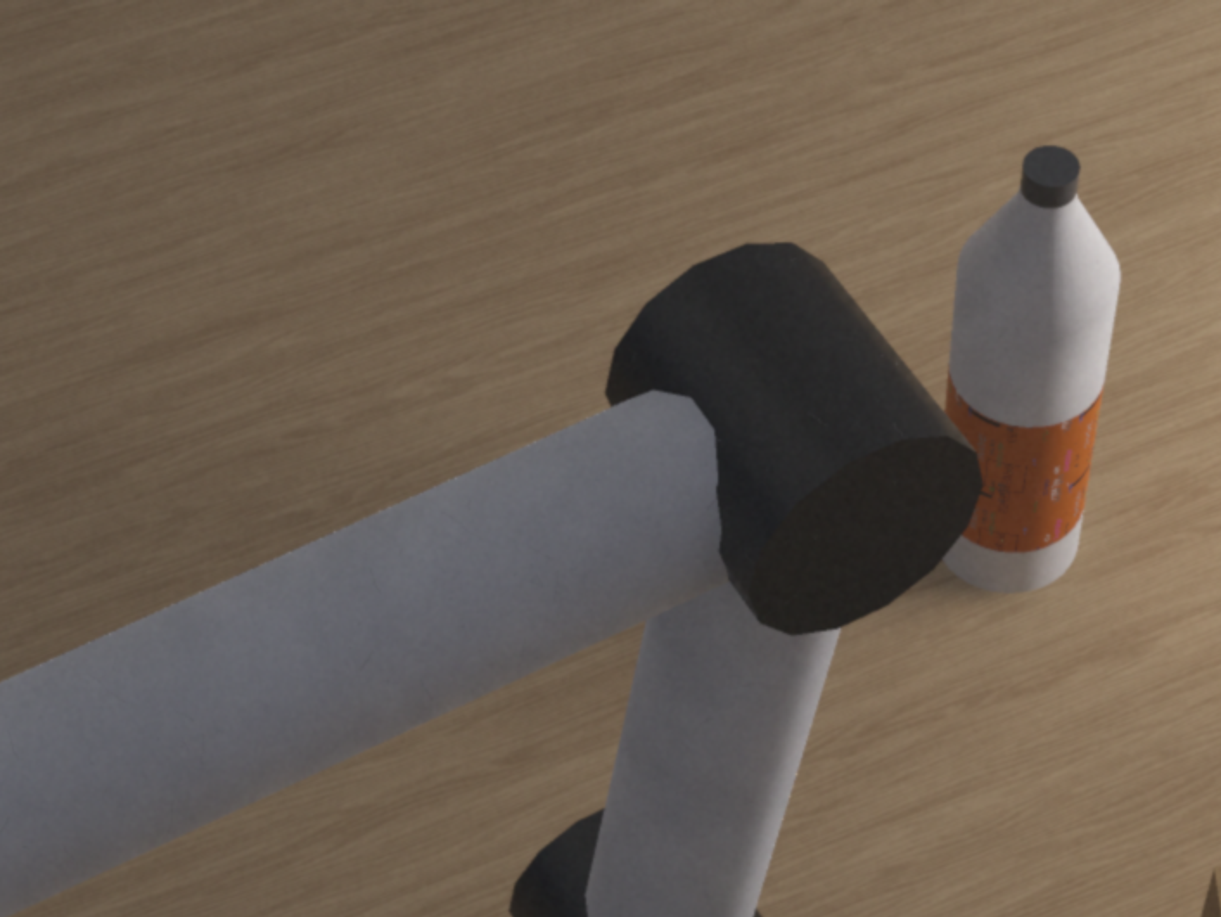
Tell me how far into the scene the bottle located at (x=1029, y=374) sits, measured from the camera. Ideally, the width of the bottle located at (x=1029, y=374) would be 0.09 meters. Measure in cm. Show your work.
Actual size ~ 8.4 cm
Edges: (950, 359), (1103, 378)
Apparent size = sqrt((1103 - 950)**2 + (378 - 359)**2) = 154 px
Focal length ~ 2660 px
Depth = focal length * actual size / apparent size = 2660 * 8.4 / 154 = 145.1 cm
